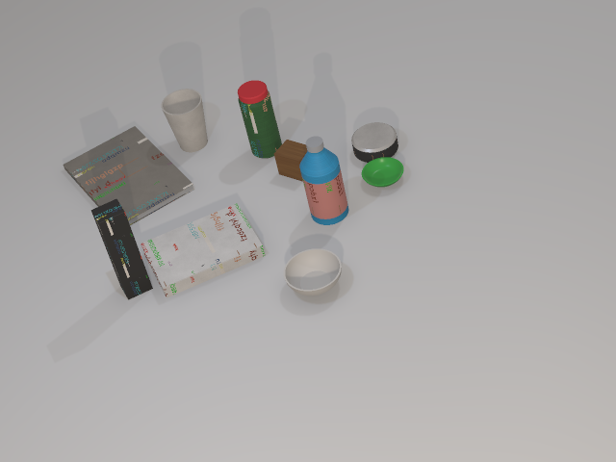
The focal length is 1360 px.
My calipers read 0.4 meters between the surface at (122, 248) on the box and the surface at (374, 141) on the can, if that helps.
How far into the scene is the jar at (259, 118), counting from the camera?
1.9 meters
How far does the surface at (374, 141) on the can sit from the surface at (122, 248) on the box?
0.4 meters
